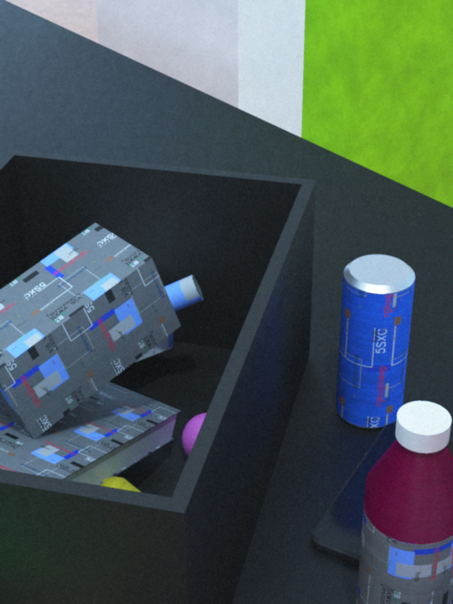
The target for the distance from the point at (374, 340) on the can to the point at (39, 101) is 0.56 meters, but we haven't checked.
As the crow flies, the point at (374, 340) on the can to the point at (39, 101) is 0.774 meters.
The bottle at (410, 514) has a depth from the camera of 0.609 meters.
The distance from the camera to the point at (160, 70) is 1.857 meters.
